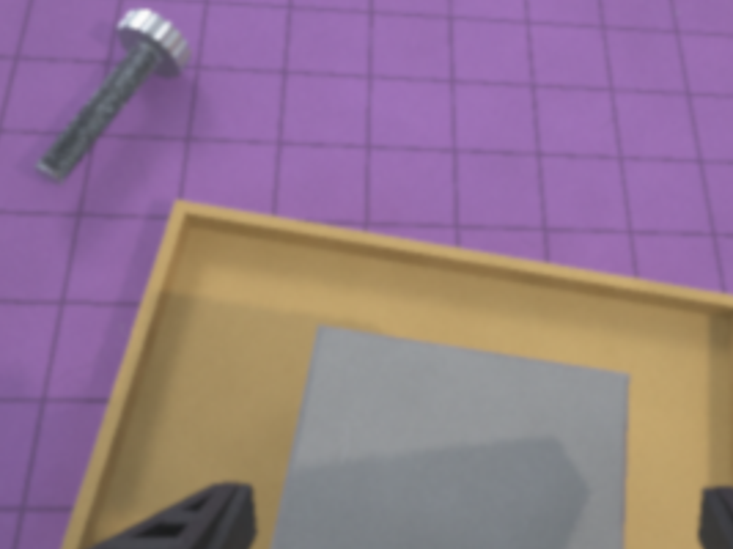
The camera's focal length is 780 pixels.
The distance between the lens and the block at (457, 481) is 6.1 inches.
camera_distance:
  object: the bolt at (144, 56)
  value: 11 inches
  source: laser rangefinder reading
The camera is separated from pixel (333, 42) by 12 inches.
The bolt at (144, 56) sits 11 inches from the camera.
